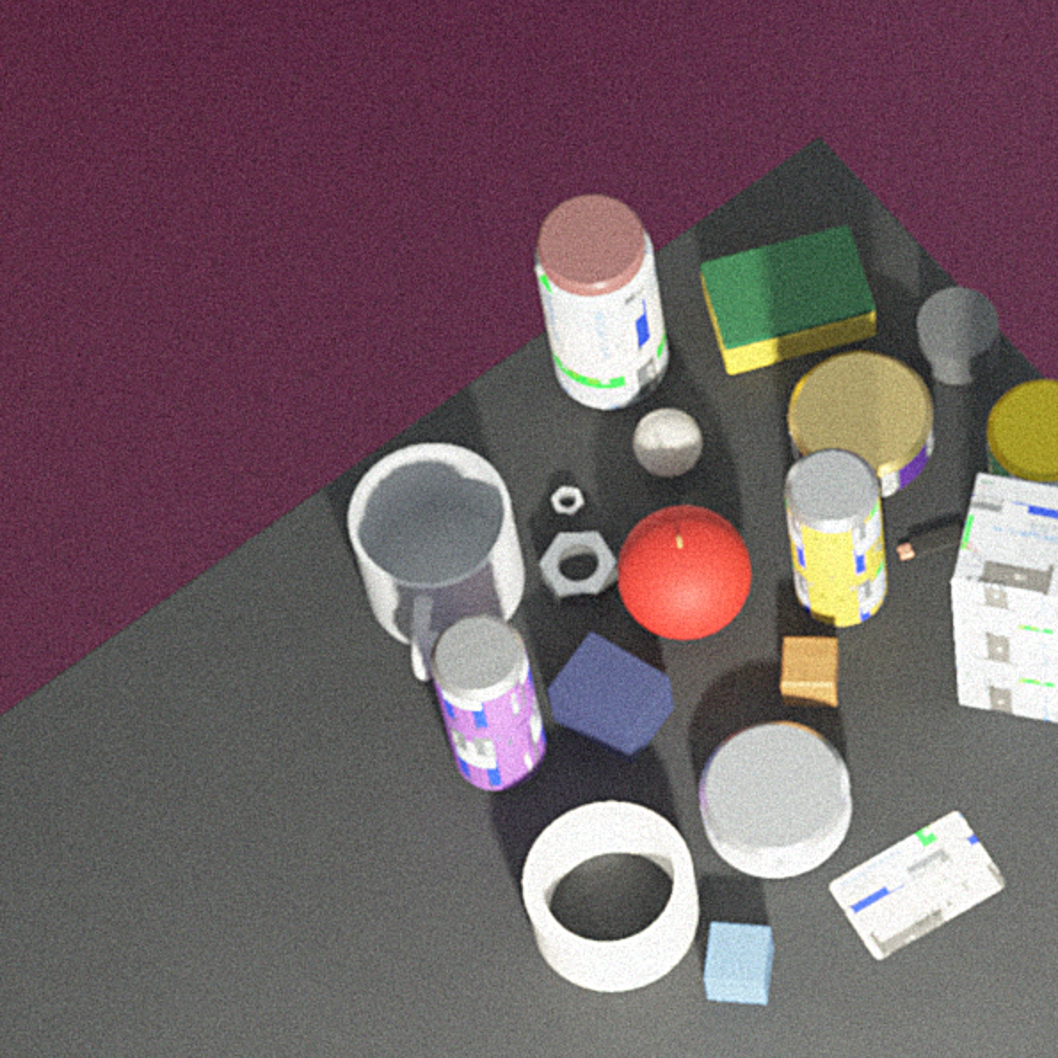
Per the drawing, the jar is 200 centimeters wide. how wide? Roughly 7 centimeters. The 200 centimeters figure must have the wrong number or unit.
